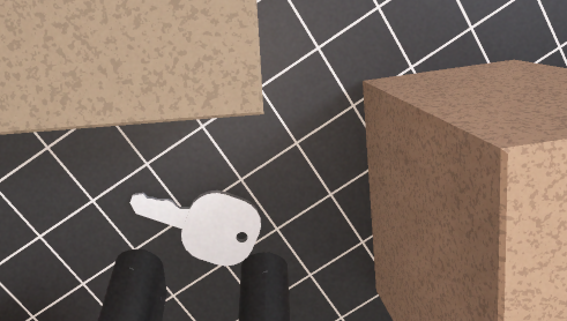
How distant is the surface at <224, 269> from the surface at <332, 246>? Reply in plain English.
About 0.039 m, straight-line.
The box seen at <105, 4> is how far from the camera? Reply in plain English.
Estimated at 0.109 m.
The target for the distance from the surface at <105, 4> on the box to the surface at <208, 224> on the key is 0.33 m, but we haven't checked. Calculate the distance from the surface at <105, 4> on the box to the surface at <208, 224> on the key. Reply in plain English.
I get 0.084 m.
